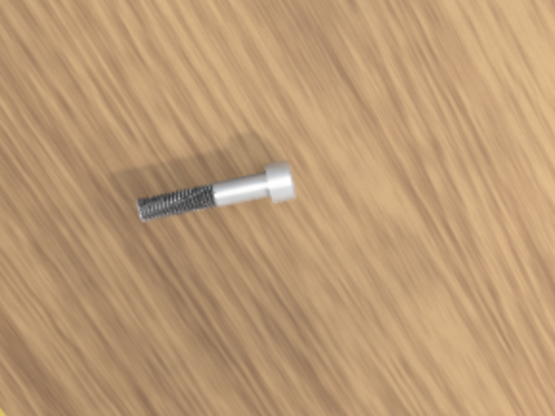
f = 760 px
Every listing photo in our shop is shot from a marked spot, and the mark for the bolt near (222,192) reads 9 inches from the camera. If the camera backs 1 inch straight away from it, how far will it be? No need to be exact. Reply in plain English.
It works out to 10 inches.
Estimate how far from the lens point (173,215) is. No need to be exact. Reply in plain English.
That's 9 inches.
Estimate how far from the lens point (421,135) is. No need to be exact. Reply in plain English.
It's 9 inches away.
